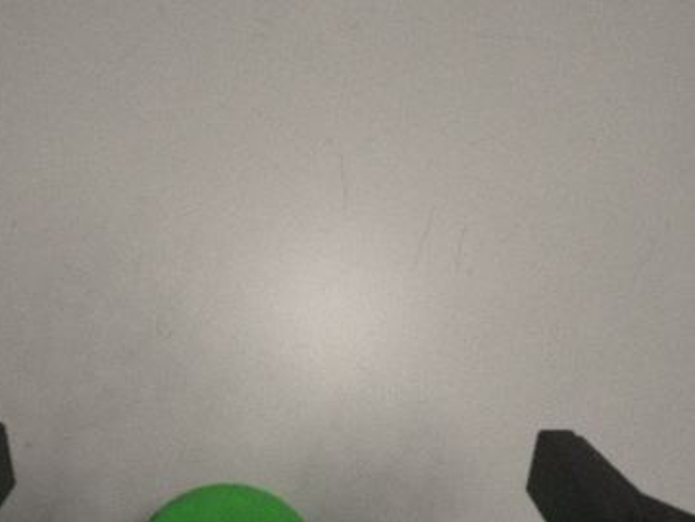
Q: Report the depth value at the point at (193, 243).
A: 21.1 centimeters
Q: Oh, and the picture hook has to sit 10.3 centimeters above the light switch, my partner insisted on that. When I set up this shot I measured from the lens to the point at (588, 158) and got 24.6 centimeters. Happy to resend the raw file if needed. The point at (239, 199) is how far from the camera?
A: 21.7 centimeters
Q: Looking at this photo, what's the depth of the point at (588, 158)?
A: 24.6 centimeters
